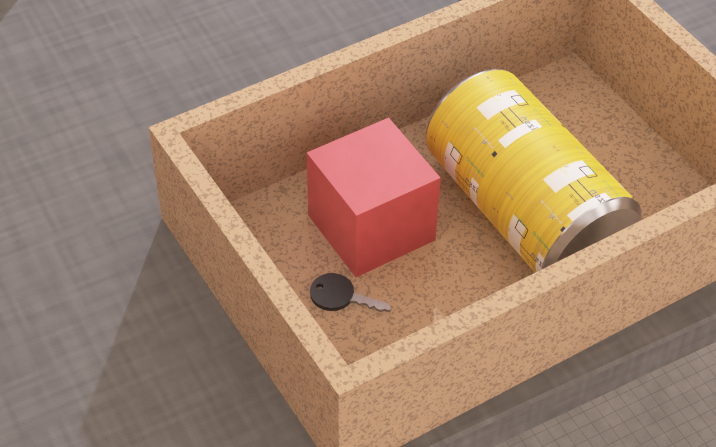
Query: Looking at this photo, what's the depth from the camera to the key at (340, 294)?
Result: 77.4 centimetres, roughly.
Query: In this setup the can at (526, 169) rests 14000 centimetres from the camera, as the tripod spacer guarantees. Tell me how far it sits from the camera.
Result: Roughly 75.6 centimetres. The 14000 centimetres figure must have the wrong number or unit.
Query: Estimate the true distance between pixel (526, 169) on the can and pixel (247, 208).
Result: Estimated: 16.7 centimetres.
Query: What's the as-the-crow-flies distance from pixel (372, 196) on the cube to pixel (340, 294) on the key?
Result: Looks like 6 centimetres.
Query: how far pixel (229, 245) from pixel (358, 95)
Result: 15.1 centimetres
